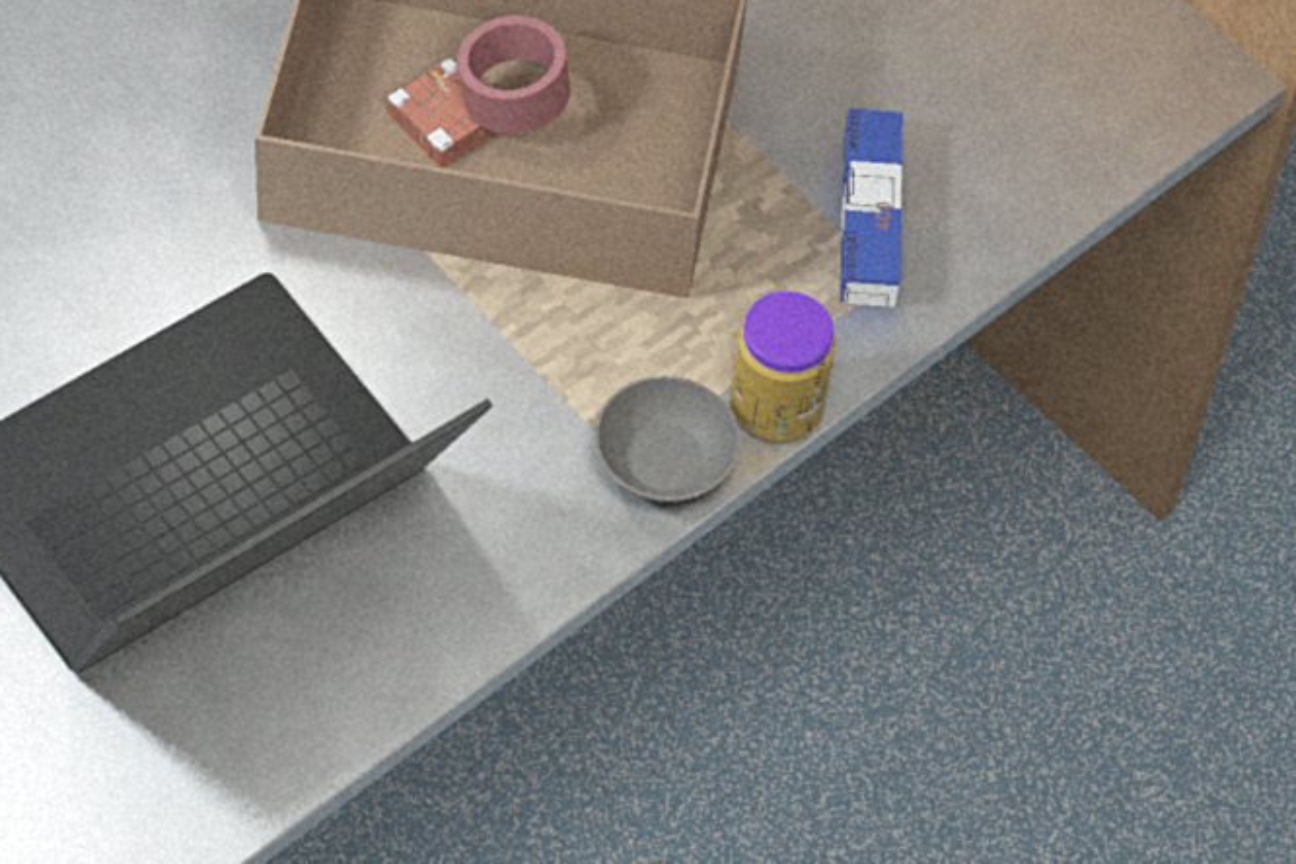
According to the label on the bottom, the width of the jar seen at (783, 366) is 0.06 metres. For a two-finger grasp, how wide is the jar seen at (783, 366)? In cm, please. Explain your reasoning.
True size = 6.0 cm (from the question)
There's nothing to calculate: the width is 6.0 cm.
